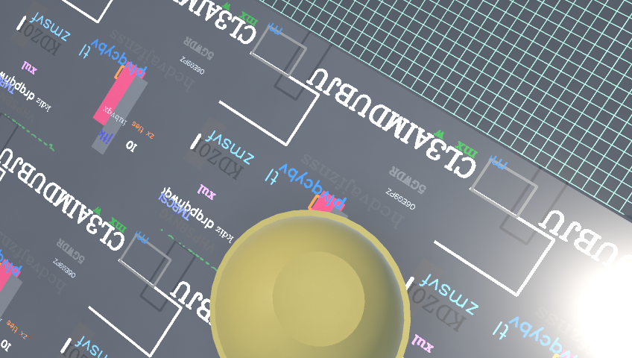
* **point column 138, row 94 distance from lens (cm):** 28.9
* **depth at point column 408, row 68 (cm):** 117
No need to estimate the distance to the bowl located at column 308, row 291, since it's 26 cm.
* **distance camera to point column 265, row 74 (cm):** 27.8
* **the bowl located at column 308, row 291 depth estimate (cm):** 26
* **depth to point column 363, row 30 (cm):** 120.8
